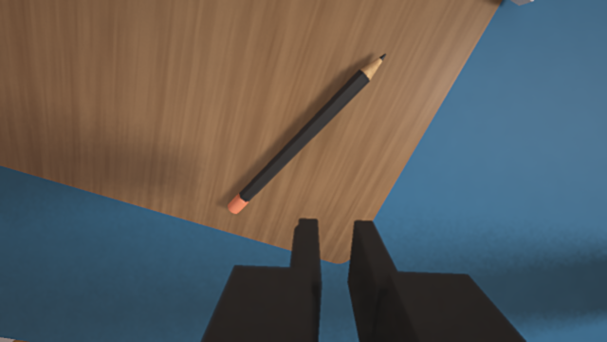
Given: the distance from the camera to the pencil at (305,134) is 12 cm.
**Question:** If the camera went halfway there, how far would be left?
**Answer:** 6 cm.

